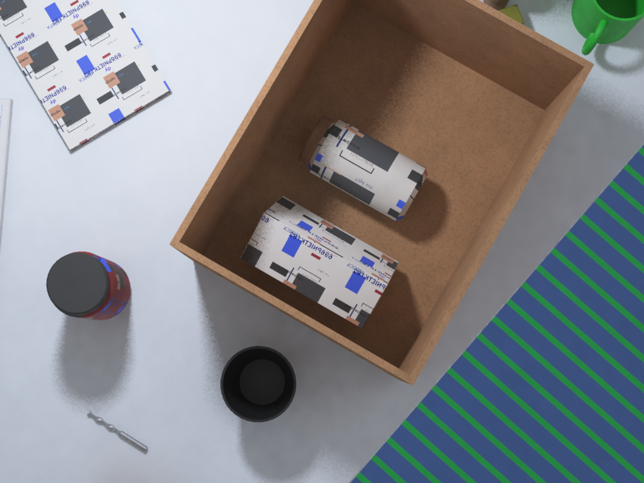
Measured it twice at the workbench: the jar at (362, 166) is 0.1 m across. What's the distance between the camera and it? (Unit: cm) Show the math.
True size ~ 10.0 cm, as given
Opposite edges: (347, 192), (376, 140)
Size in pixels = sqrt((376 - 347)**2 + (192 - 140)**2) = 60 px
Focal length ~ 1100 px
Depth = focal length * true size / size in pixels = 1100 * 10.0 / 60 = 183.3 cm
